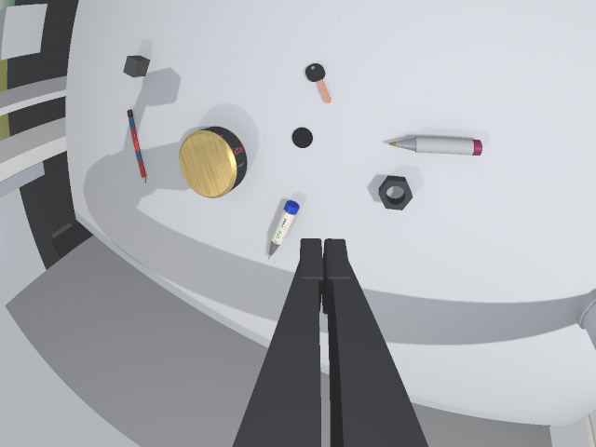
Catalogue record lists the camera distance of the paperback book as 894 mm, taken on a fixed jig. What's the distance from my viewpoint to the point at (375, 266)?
327 mm
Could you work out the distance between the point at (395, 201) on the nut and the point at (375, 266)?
98 mm
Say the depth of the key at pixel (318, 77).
237 mm
